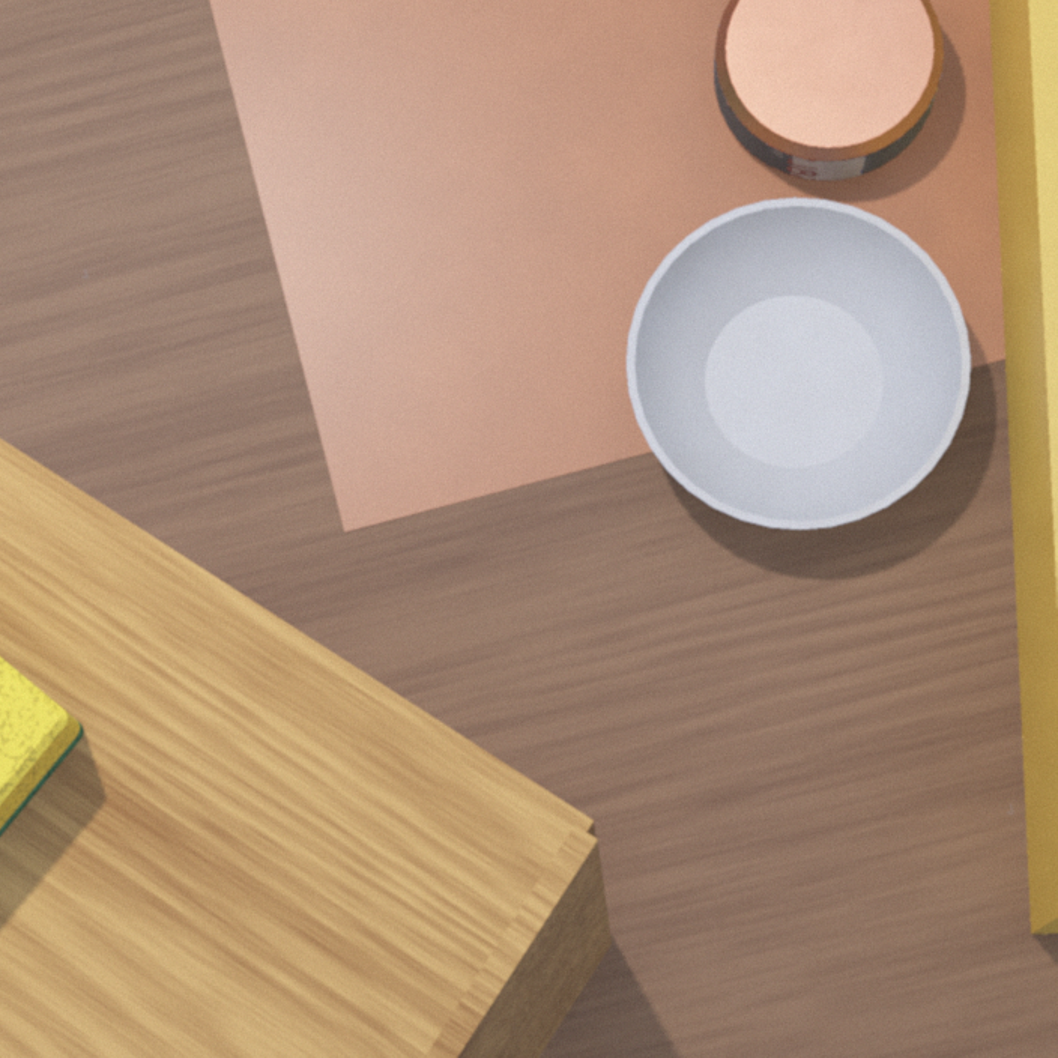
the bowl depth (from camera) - 4.2 feet
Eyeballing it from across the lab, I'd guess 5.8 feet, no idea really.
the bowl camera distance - 4.2 feet
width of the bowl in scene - 0.4 feet
